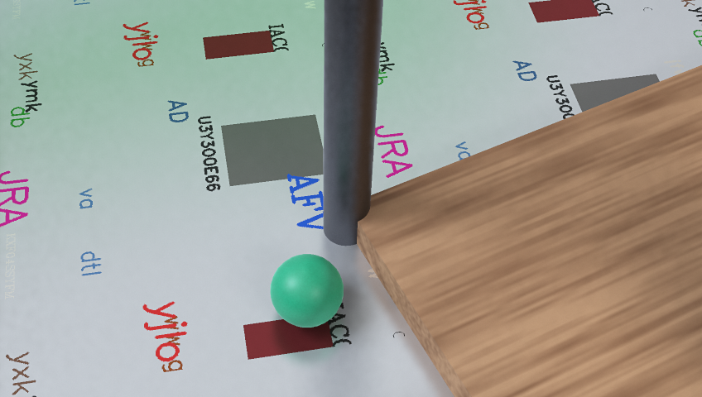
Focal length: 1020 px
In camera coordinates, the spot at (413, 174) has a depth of 469 millimetres.
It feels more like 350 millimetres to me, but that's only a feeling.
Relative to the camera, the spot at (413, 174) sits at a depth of 469 millimetres.
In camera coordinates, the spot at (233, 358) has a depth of 407 millimetres.
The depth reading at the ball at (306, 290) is 396 millimetres.
